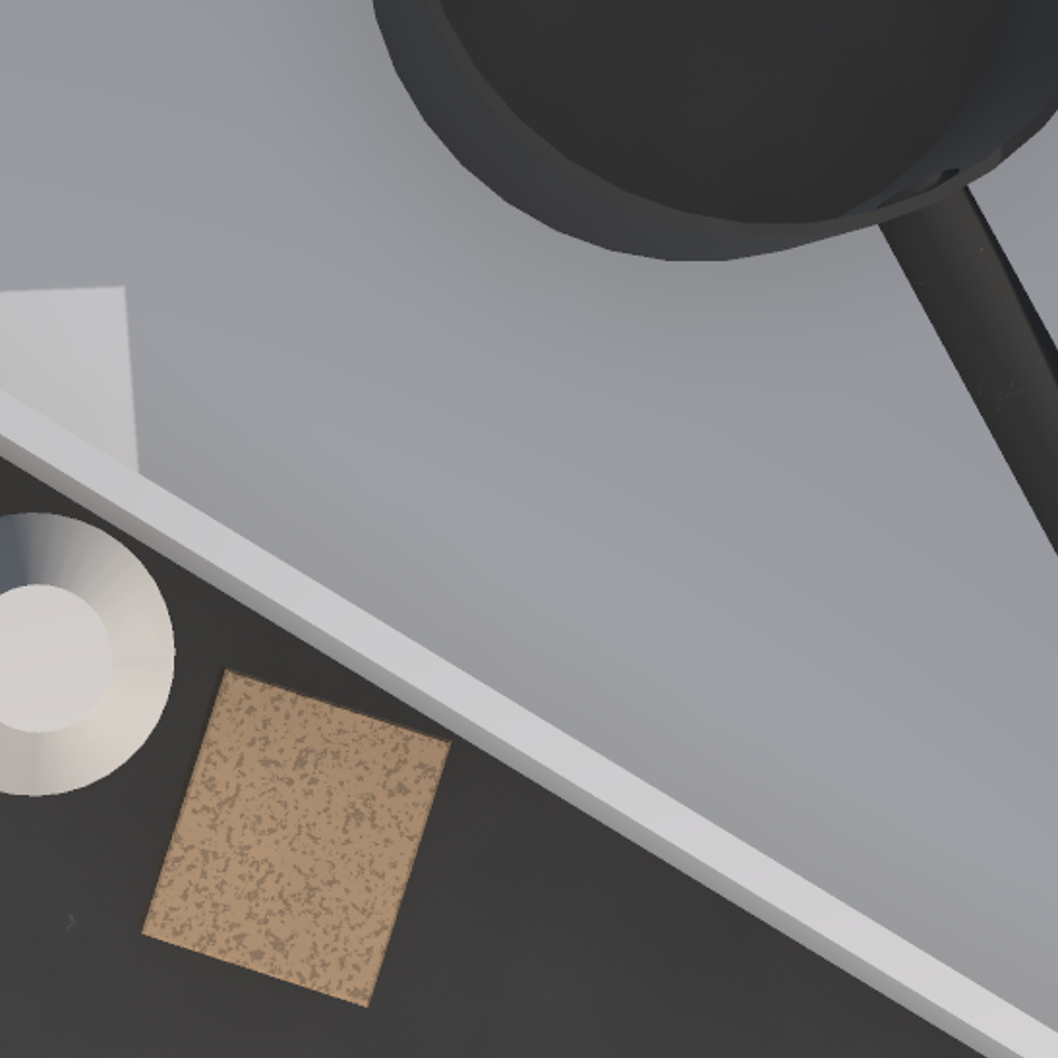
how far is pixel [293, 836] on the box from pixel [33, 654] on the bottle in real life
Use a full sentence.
Measured point to point, pixel [33, 654] on the bottle and pixel [293, 836] on the box are 17.2 cm apart.
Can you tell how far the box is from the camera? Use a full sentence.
The box is at a depth of 92.8 cm.
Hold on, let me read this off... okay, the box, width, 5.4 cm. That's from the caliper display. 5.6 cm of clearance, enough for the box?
Yes
